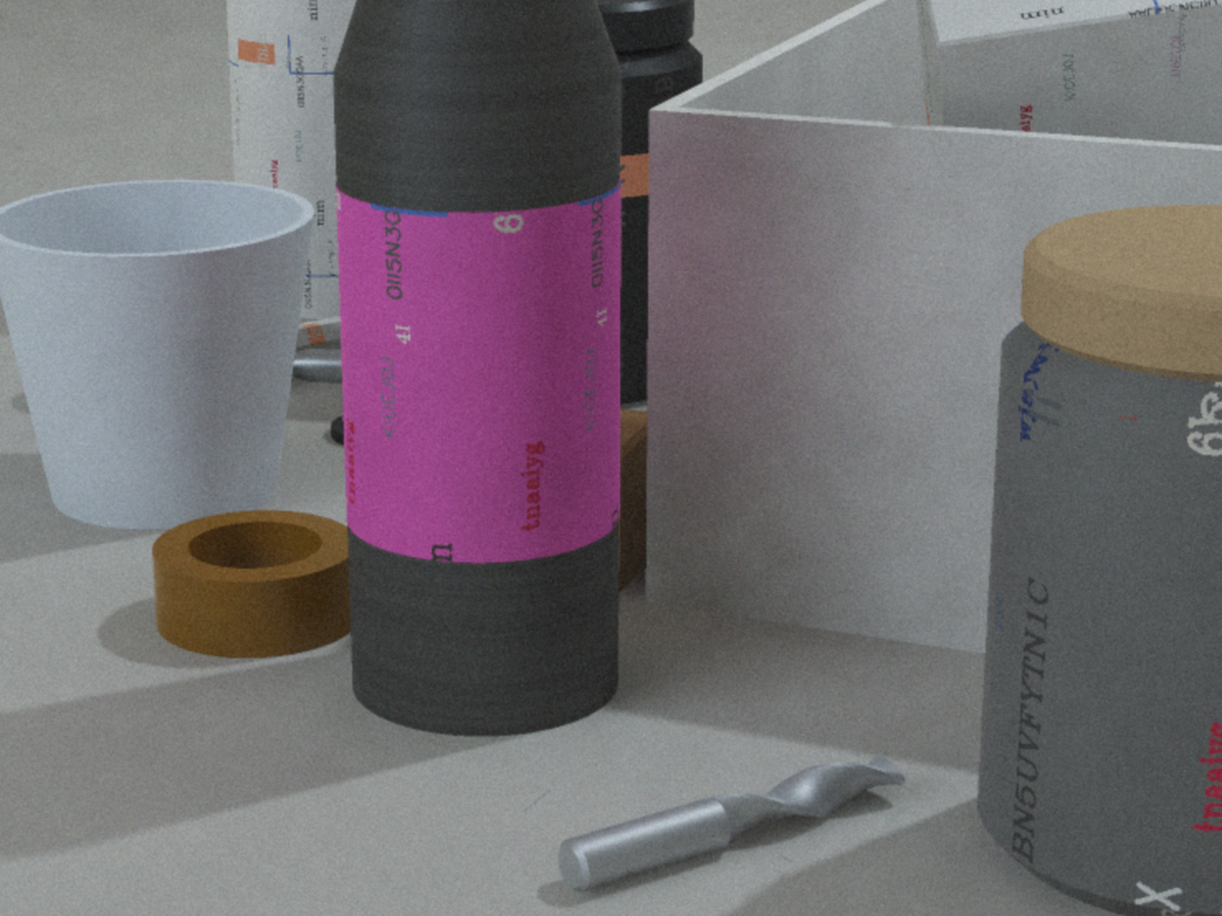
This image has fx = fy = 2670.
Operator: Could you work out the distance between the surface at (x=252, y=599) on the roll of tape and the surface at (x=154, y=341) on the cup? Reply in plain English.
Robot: Roughly 9 cm.
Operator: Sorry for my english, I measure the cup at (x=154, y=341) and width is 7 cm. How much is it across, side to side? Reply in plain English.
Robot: 7 cm
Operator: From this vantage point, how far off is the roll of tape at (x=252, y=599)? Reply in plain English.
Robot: That's 59 cm.
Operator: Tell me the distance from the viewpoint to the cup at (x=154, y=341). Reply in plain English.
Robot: That's 65 cm.
